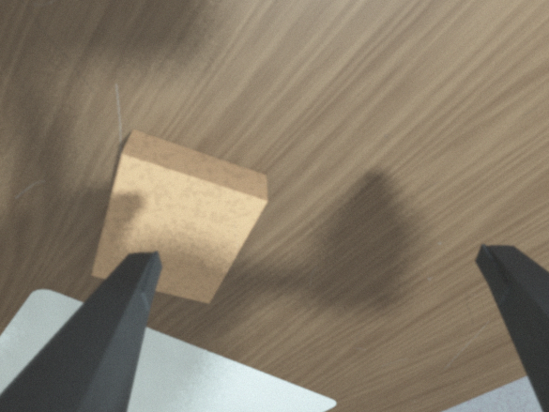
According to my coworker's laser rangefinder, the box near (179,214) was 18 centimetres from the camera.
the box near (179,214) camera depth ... 18 centimetres
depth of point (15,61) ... 15.3 centimetres
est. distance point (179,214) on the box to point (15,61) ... 9 centimetres
